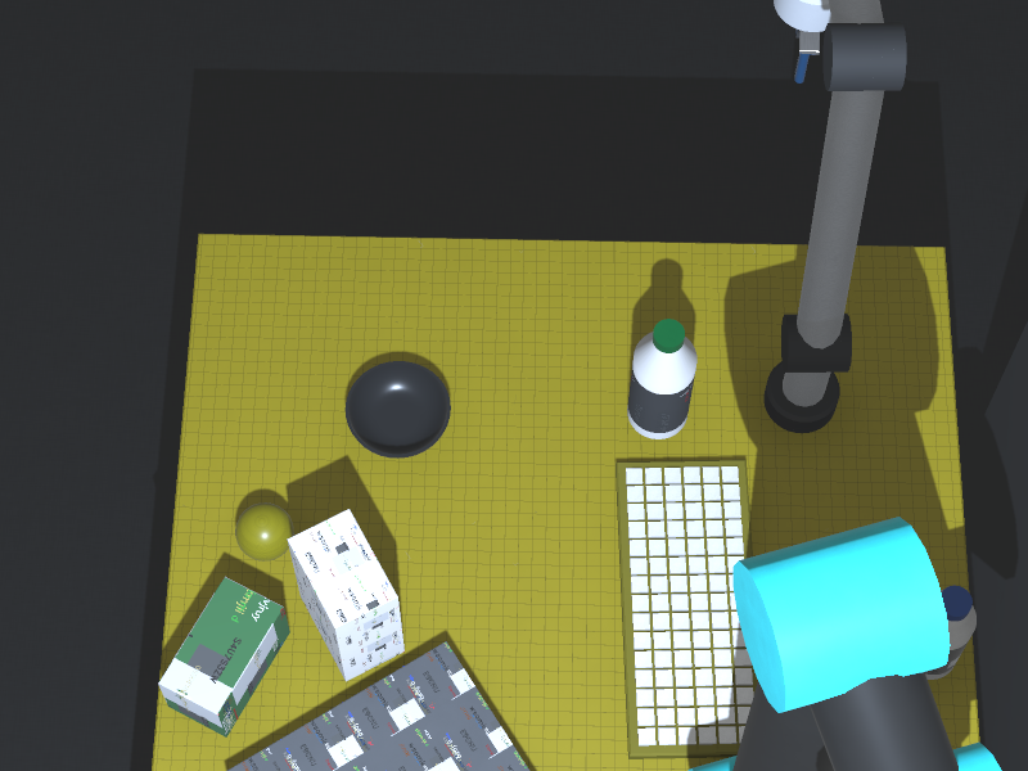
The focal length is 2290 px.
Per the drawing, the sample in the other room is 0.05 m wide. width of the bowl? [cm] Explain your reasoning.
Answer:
Depth ≈ 229.3 cm
Edges: (362, 444), (433, 374)
Size in pixels = √((433 - 362)² + (444 - 374)²) = 100 px
Physical size = depth × size in pixels / focal length = 229.3 × 100 / 2290 = 10.0 cm
